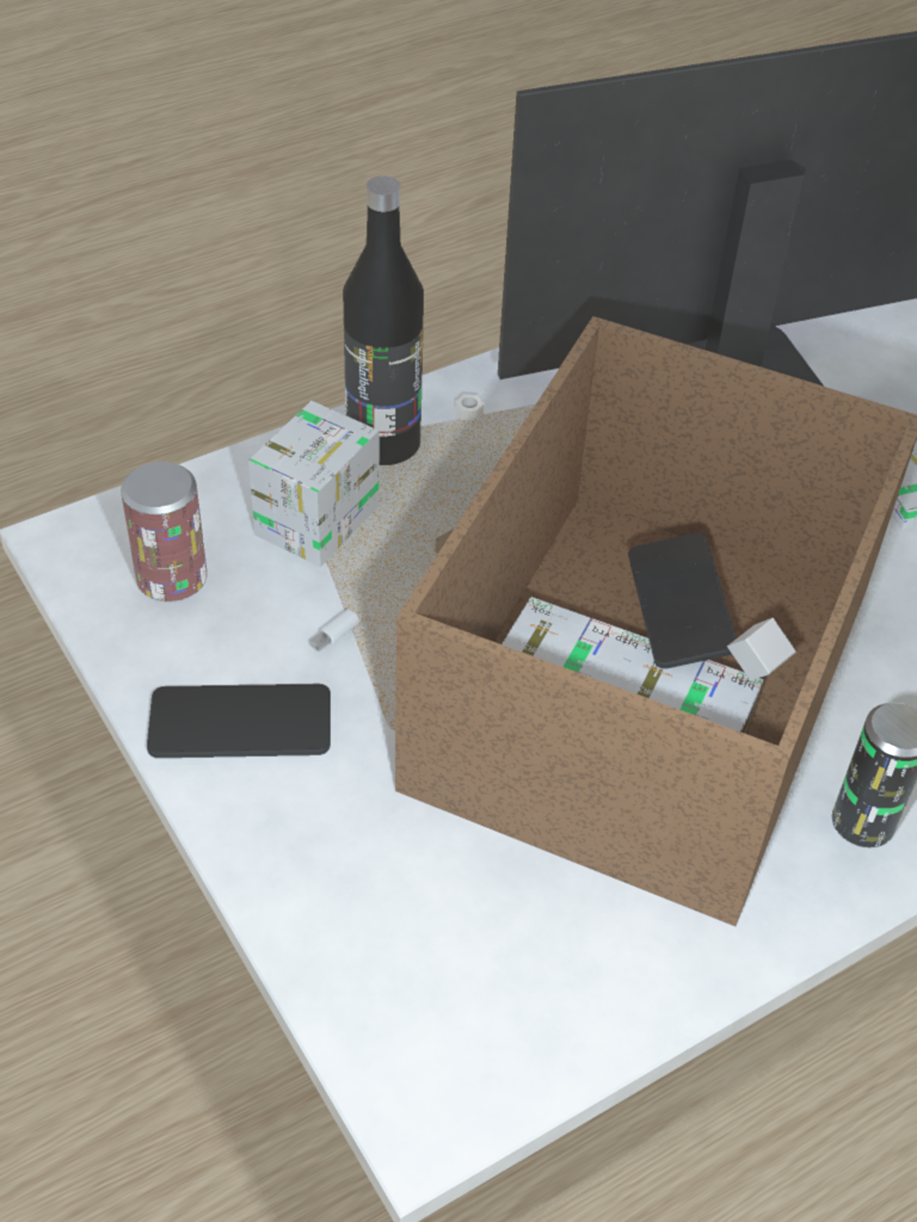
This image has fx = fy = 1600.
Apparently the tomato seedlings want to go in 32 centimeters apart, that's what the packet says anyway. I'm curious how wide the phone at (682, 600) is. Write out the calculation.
Depth ~ 137.2 cm
Edge pixels: (641, 610), (721, 591)
Size in the image = sqrt((721 - 641)**2 + (610 - 591)**2) = 82 px
Real size = depth * size in the image / focal length = 137.2 * 82 / 1600 = 7.0 cm
